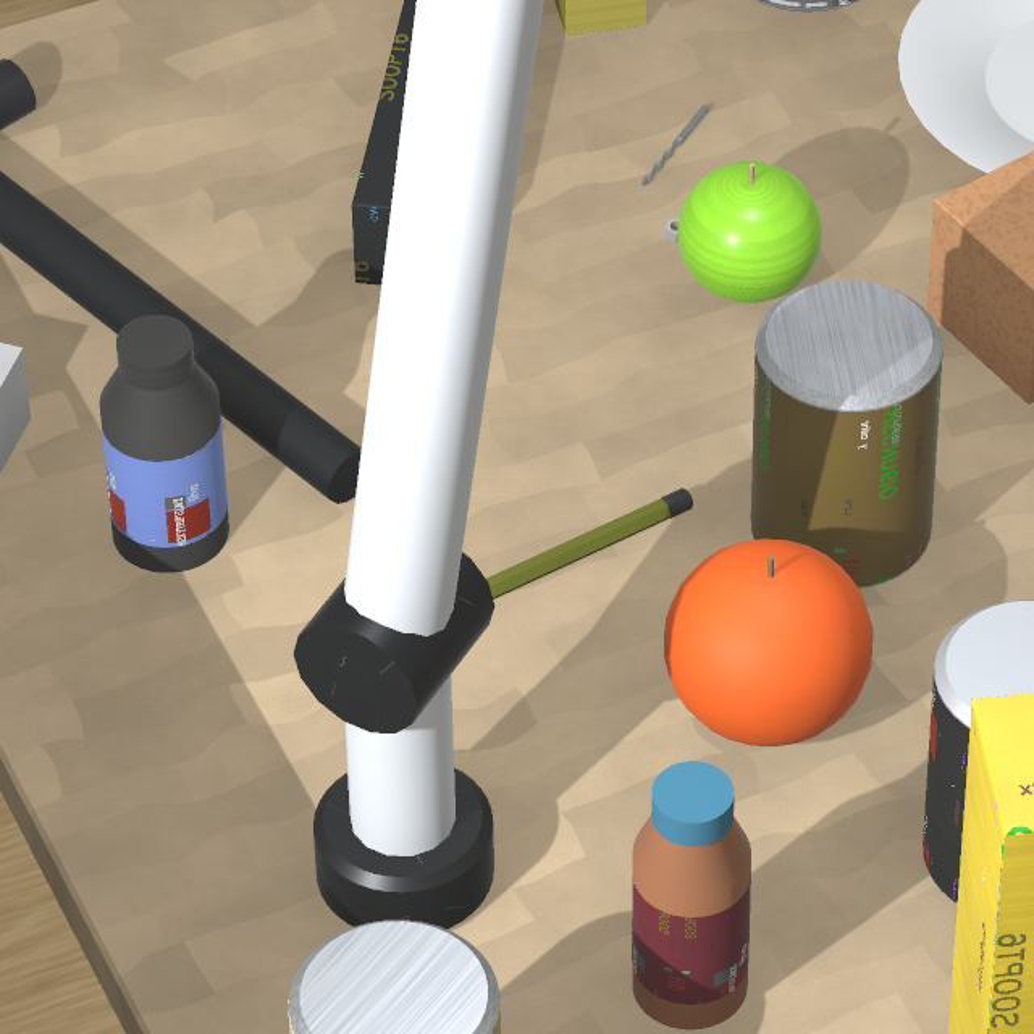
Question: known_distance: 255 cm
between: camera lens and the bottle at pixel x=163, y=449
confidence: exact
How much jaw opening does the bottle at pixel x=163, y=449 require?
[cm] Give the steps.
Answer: Distance from the camera ≈ 255.0 cm (given)
Edges: (103, 449), (222, 438)
Size in pixels = √((222 − 103)² + (449 − 438)²) = 120 px
Focal length ≈ 5280 px
Real size = distance from the camera × size in pixels ÷ focal length = 255.0 × 120 ÷ 5280 = 5.8 cm
